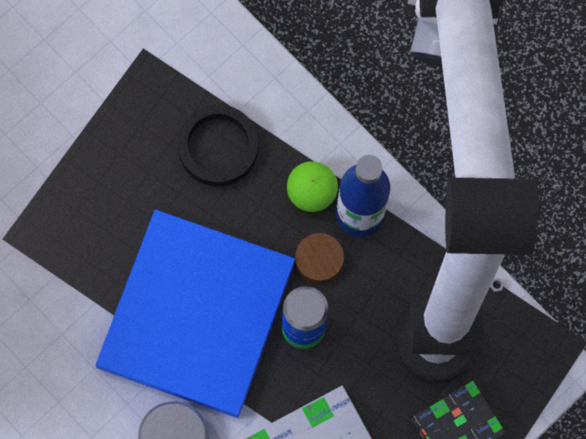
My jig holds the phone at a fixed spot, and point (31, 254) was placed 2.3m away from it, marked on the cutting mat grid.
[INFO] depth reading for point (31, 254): 2.3m
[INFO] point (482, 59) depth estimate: 1.8m
